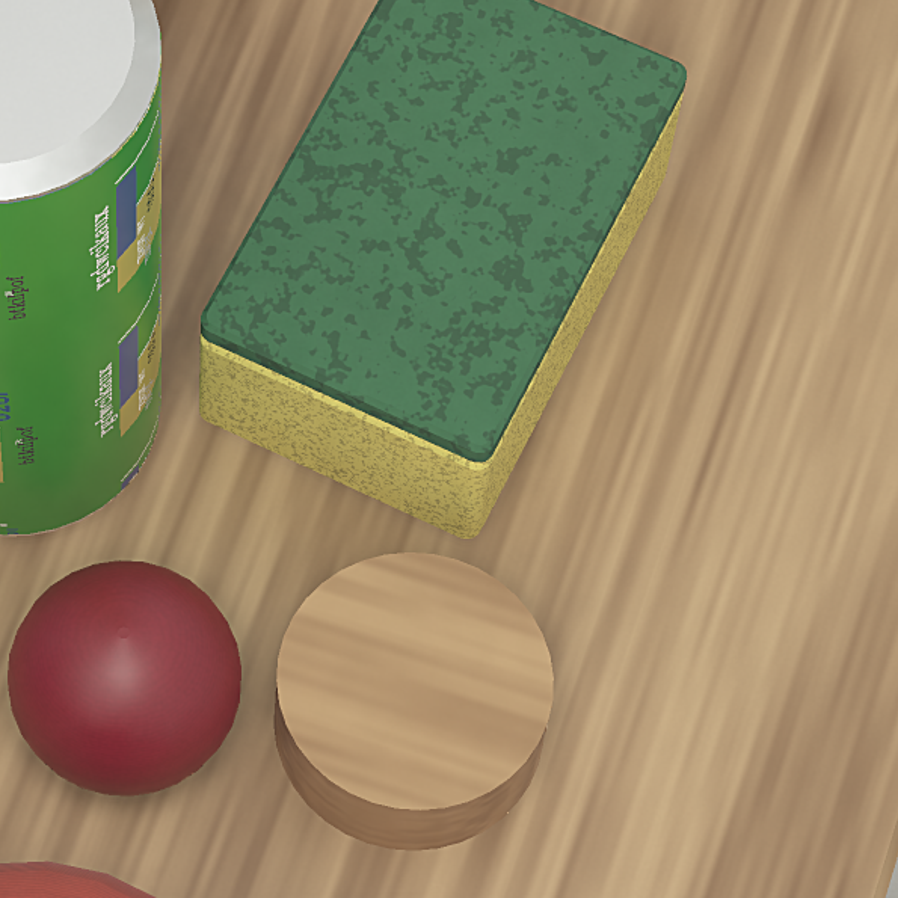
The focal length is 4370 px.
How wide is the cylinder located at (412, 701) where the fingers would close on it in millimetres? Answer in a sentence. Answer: The physical width of the cylinder located at (412, 701) comes out to 46 mm.
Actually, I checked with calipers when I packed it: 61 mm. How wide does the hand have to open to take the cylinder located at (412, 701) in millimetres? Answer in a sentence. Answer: In reality, the cylinder located at (412, 701) is 61 mm wide.
